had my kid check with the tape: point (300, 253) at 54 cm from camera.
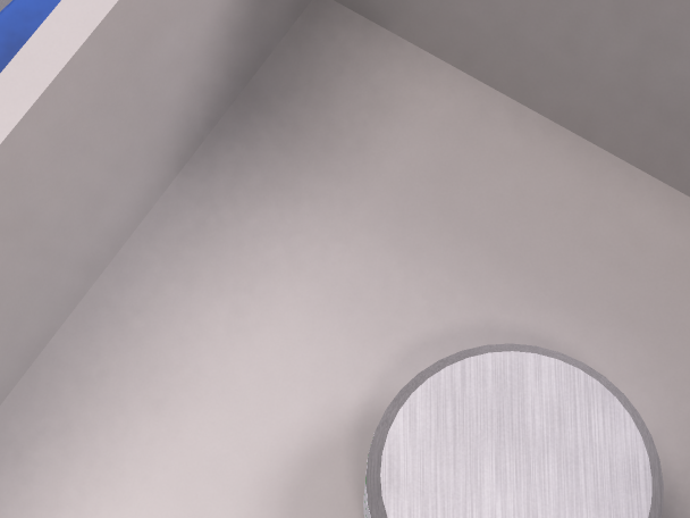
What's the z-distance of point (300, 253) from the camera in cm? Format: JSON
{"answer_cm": 54}
